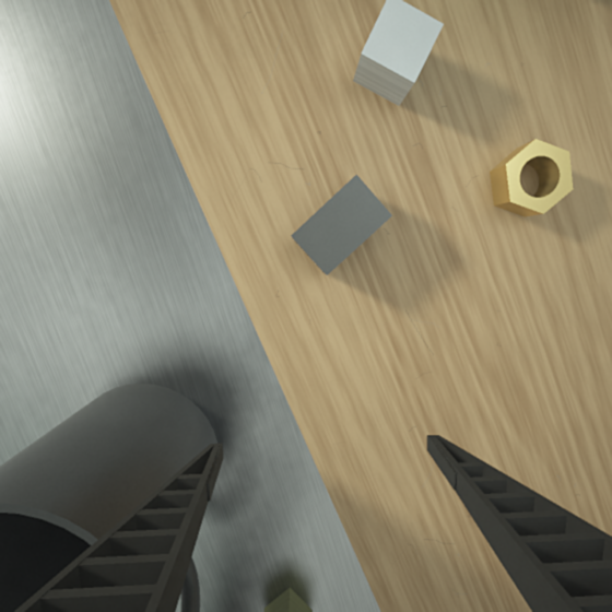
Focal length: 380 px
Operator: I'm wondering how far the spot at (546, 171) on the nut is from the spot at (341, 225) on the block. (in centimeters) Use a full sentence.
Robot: Between the spot at (341, 225) on the block and the spot at (546, 171) on the nut, the distance is 11.5 centimetres.
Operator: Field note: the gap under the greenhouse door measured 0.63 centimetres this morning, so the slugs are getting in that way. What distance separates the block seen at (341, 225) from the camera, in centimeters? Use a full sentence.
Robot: The camera sees the block seen at (341, 225) at a depth of 18.3 centimetres.
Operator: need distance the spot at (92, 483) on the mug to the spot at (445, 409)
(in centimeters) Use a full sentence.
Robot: Measured in 3D, the distance from the spot at (92, 483) on the mug to the spot at (445, 409) is 18.2 centimetres.
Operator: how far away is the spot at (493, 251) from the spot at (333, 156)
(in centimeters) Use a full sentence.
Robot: The vector from the spot at (333, 156) to the spot at (493, 251) has a length of 10.3 centimetres.
